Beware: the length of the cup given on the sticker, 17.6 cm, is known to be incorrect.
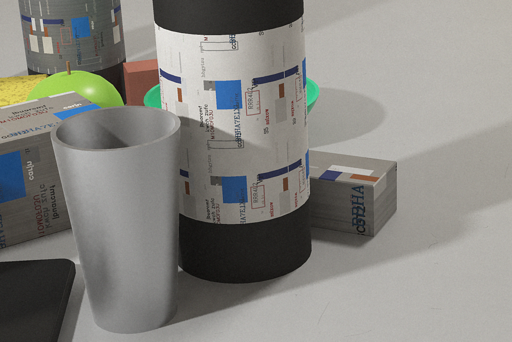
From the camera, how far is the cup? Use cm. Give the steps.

Real size: about 12.8 cm
Edge pixels: (112, 332), (115, 106)
Size in the image = sqrt((115 - 112)^2 + (332 - 106)^2) = 226 px
Focal length: about 1090 px
Distance = focal length * real size / size in the image = 1090 * 12.8 / 226 = 61.7 cm
